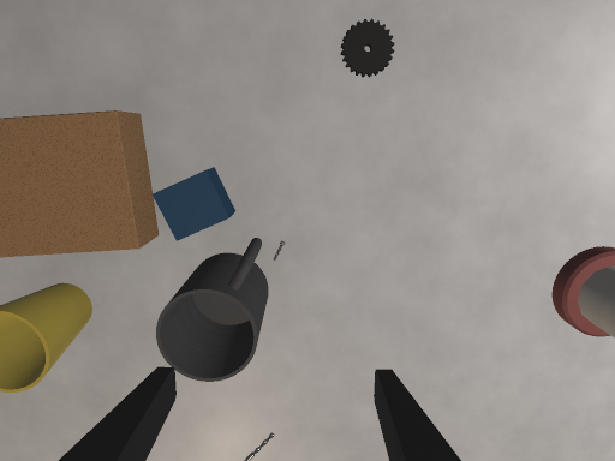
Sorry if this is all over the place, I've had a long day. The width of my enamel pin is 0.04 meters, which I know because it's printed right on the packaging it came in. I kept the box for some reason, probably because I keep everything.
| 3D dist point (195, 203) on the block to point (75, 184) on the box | 0.1 meters |
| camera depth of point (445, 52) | 0.36 meters |
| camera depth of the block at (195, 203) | 0.36 meters |
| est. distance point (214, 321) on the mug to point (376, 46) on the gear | 0.3 meters |
